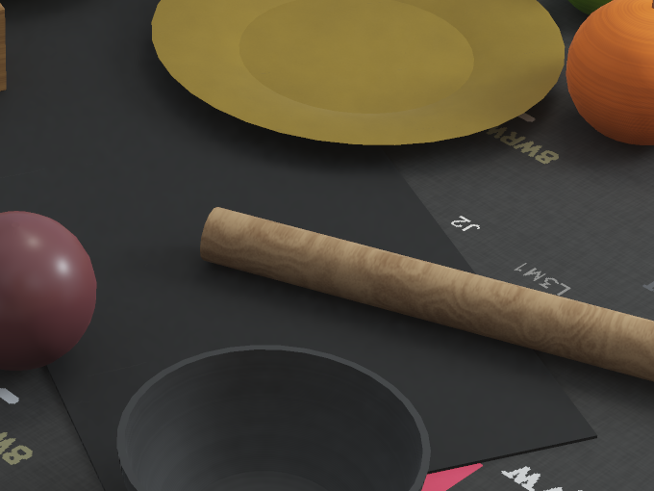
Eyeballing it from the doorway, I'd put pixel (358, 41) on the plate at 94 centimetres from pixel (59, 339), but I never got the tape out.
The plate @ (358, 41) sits 120.9 centimetres from the camera.
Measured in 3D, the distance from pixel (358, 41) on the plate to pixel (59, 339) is 32.9 centimetres.
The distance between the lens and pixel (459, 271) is 100.7 centimetres.
